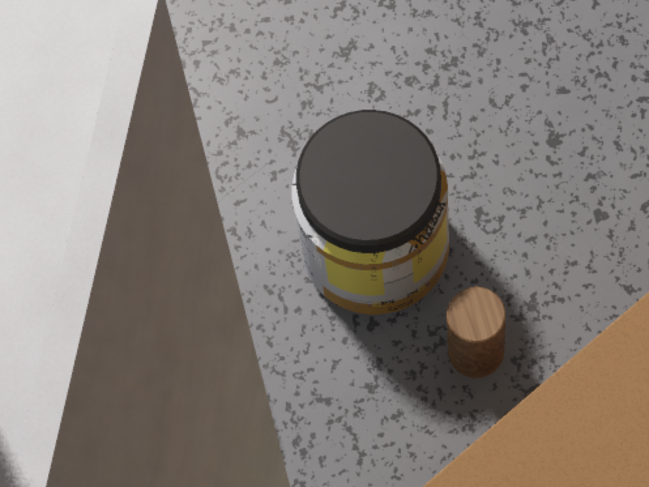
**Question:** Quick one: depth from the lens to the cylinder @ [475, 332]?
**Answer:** 129.4 cm

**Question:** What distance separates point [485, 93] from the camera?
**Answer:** 140 cm

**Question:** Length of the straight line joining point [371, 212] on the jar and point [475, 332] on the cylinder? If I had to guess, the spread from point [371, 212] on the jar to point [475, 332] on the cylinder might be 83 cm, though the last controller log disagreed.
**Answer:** 7.9 cm

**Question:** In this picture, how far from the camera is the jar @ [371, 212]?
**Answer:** 127.2 cm

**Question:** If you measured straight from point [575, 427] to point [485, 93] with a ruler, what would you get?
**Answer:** 21.6 cm

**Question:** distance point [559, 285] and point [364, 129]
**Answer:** 14.6 cm

